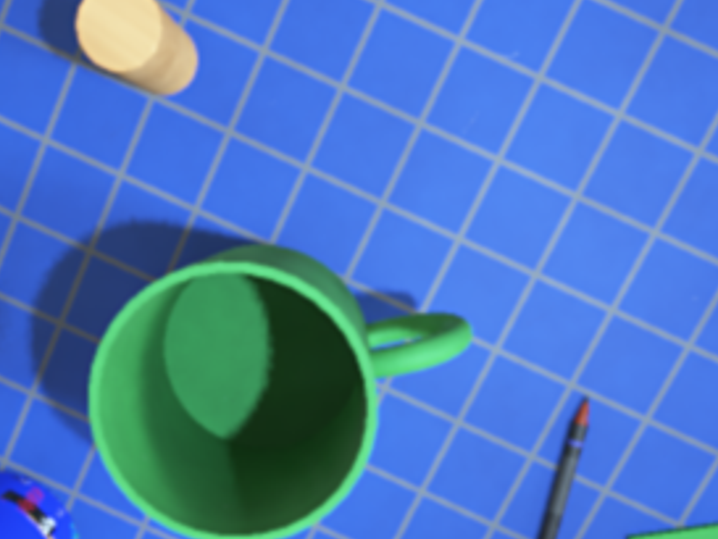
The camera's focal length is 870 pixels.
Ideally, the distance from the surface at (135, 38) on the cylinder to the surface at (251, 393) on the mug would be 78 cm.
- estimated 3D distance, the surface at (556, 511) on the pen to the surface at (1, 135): 29 cm.
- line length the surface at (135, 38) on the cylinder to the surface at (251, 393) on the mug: 15 cm.
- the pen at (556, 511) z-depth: 37 cm.
